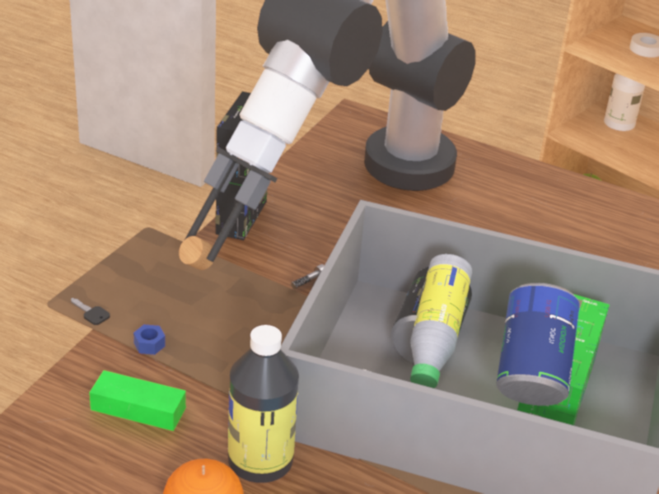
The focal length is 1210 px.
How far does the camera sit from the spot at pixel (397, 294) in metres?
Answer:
1.53 m
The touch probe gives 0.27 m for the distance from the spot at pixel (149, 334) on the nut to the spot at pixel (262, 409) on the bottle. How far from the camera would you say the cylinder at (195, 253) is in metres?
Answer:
1.4 m
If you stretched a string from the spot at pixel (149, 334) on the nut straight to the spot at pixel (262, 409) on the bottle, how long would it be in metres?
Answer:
0.27 m
